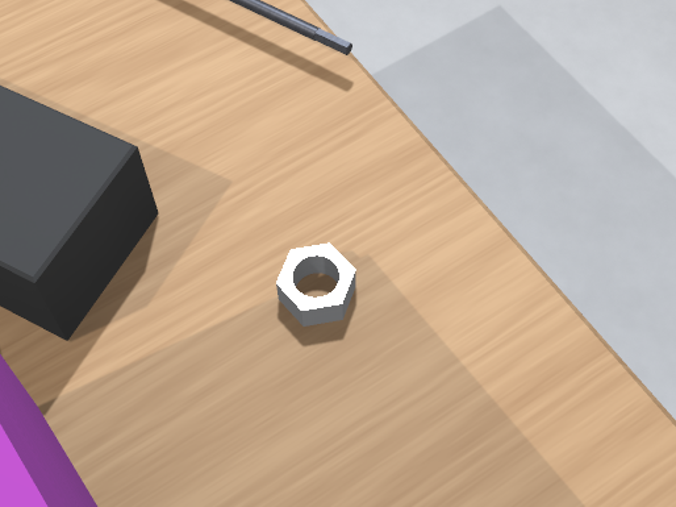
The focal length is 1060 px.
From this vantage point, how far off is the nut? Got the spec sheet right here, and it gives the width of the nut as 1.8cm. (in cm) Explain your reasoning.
Real size ≈ 1.8 cm (as stated)
Edge pixels: (278, 291), (356, 278)
Apparent size = √((356 - 278)² + (291 - 278)²) = 79 px
Depth = focal length × real size / apparent size = 1060 × 1.8 / 79 = 24.2 cm
